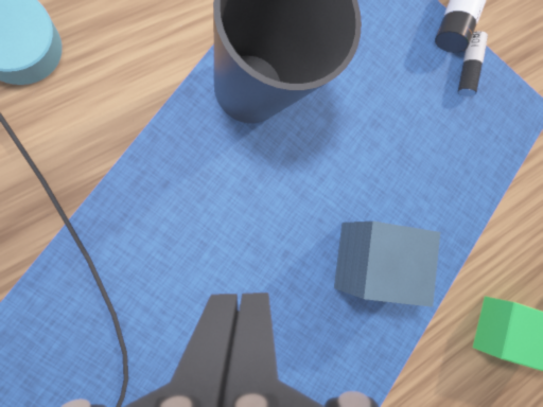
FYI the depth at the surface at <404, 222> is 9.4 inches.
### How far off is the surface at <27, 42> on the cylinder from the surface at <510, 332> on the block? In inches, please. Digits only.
11

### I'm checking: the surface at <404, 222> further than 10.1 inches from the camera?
No

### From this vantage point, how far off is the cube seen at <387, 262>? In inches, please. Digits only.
7.7

